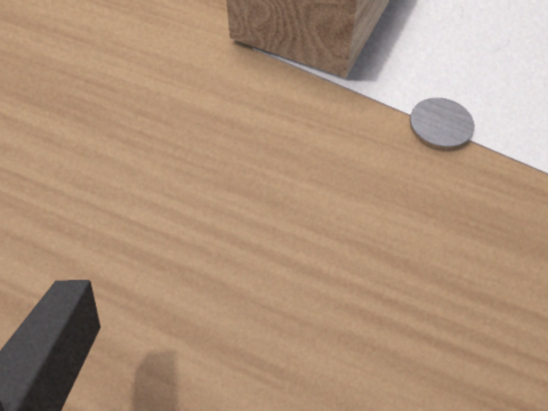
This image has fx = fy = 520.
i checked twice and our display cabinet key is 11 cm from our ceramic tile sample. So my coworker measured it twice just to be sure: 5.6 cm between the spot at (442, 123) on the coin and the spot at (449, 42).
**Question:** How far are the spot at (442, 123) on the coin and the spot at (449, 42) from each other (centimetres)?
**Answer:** 5.6 cm

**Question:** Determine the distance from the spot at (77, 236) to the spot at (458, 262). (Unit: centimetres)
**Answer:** 14.3 cm

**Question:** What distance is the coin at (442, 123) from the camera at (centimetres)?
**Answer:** 22.4 cm

